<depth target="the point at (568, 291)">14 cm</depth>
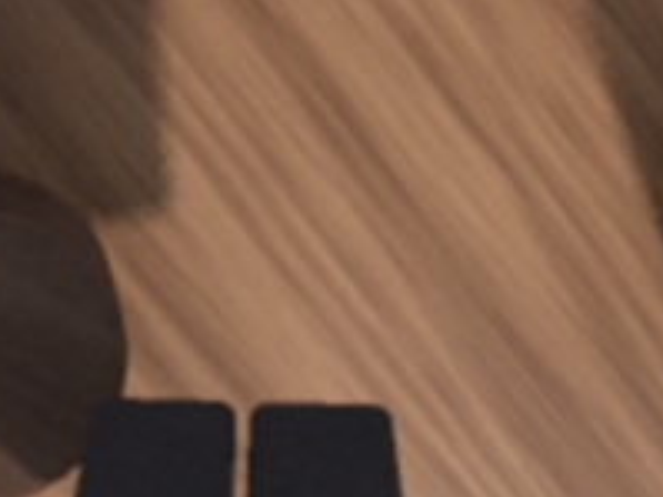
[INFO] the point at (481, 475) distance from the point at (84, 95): 5.1 cm
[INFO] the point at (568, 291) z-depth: 14 cm
